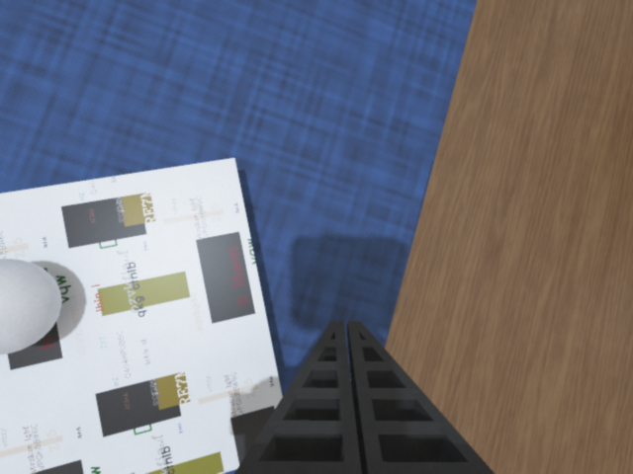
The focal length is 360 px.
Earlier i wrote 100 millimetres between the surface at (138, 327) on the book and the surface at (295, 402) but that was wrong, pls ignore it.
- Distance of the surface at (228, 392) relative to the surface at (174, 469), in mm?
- 33 millimetres
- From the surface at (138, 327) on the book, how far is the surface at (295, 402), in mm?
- 76 millimetres
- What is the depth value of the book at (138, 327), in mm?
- 137 millimetres
